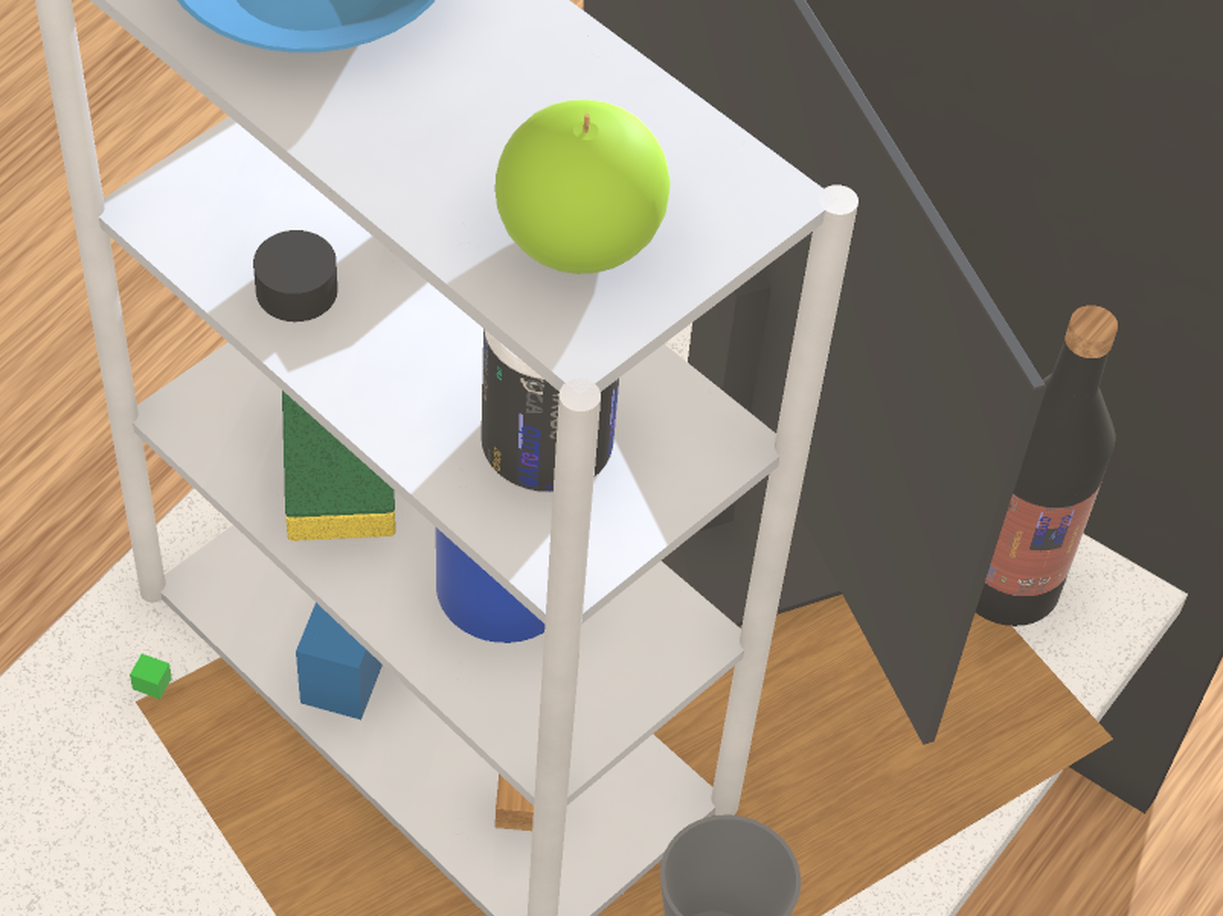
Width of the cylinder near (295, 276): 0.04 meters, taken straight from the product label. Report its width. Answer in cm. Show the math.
True size = 4.0 cm (as stated)
Answer: 4.0 cm
